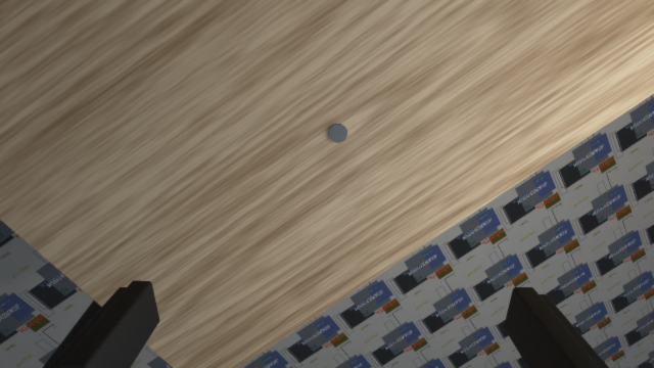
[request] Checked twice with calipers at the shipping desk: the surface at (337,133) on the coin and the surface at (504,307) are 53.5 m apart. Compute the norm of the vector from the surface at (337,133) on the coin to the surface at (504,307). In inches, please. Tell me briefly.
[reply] 53.5 m can't be right. It looks like about 53.5 in.
